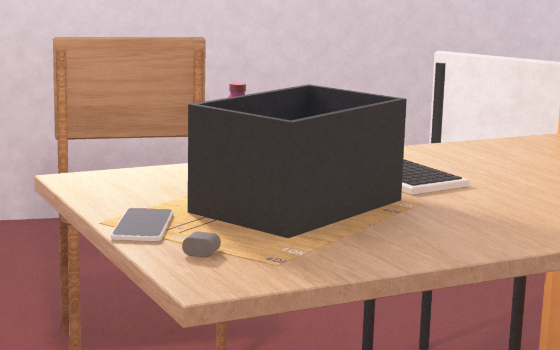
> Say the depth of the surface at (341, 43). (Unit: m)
4.44m or so.
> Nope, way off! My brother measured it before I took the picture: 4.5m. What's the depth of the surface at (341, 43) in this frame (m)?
The camera is 4.5m from the surface at (341, 43).
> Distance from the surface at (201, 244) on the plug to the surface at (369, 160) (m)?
It comes to 0.36m.
